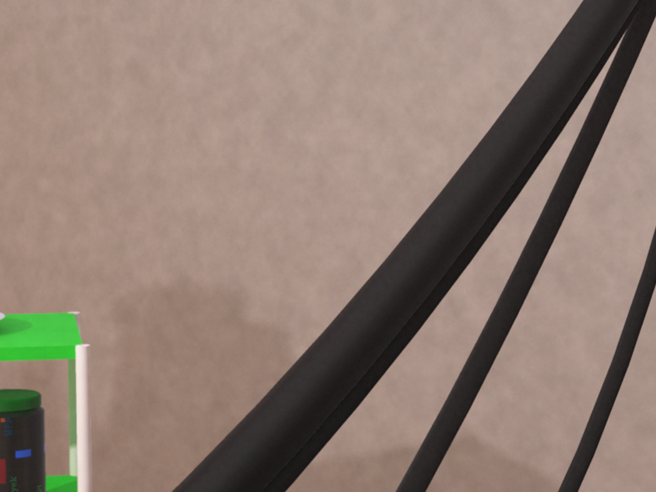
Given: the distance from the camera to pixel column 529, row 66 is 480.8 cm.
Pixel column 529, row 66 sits 480.8 cm from the camera.
